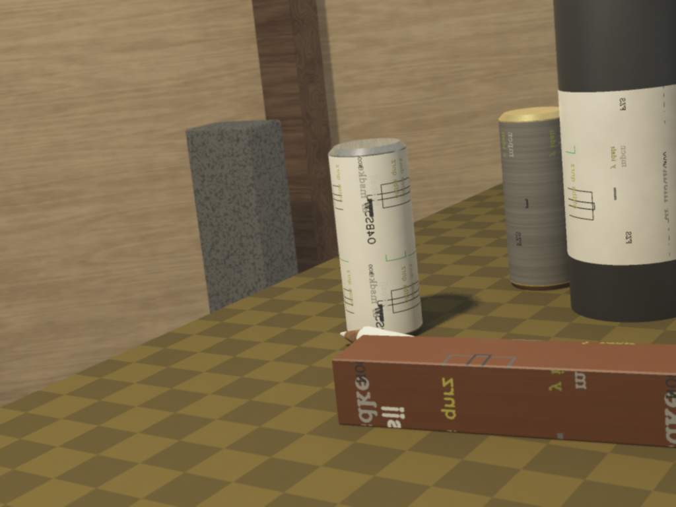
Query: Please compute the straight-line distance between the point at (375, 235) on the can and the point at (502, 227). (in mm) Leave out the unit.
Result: 360
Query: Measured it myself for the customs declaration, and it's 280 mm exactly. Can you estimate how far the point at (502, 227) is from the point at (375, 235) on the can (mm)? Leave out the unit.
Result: 280
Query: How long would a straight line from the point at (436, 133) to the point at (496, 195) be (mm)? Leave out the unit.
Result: 1628
